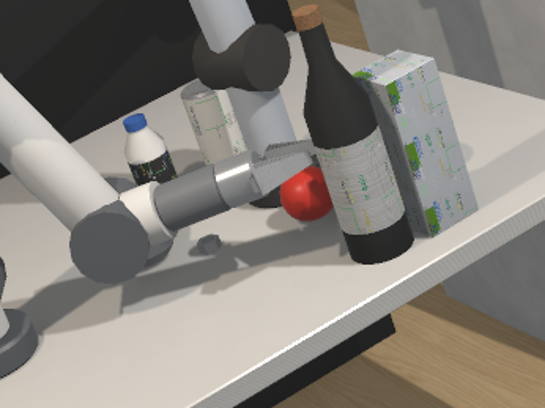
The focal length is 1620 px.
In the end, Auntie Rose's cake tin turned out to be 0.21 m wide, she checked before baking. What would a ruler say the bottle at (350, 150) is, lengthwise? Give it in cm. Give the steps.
Distance from the camera ≈ 178.8 cm
Endpoints: (303, 7), (388, 261)
Span in the image = √((388 - 303)² + (261 - 7)²) = 268 px
Actual span = distance from the camera × span in the image / focal length = 178.8 × 268 / 1620 = 29.6 cm
